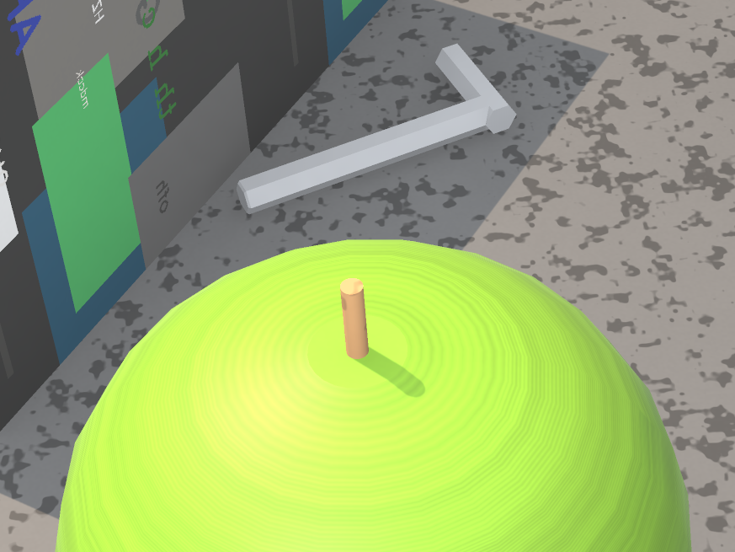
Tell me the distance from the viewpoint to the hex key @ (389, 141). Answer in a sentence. Along the camera's viewing axis, the hex key @ (389, 141) is 34.4 cm out.
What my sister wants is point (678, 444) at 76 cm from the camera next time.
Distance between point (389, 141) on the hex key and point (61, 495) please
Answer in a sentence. Point (389, 141) on the hex key and point (61, 495) are 8.8 cm apart.
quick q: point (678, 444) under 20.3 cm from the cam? no
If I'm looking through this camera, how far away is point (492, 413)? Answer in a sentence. The camera sees point (492, 413) at a depth of 21.4 cm.
